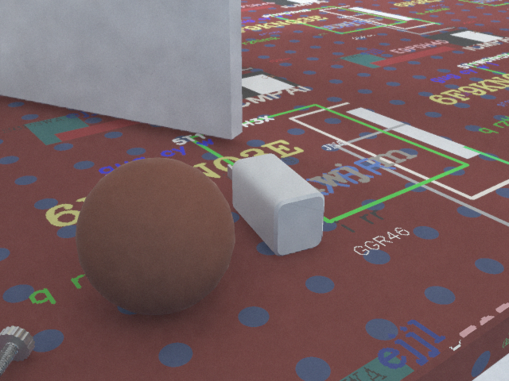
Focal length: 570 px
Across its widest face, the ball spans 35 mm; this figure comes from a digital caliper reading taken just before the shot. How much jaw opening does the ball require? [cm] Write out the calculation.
True span ~ 3.5 cm (given)
Answer: 3.5 cm
